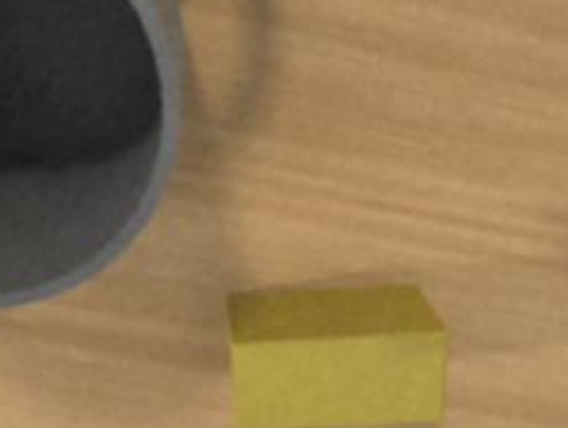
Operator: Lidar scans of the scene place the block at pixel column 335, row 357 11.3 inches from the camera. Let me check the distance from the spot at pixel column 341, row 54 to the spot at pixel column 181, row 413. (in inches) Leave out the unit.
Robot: 6
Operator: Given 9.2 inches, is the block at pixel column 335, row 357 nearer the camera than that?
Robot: Nope
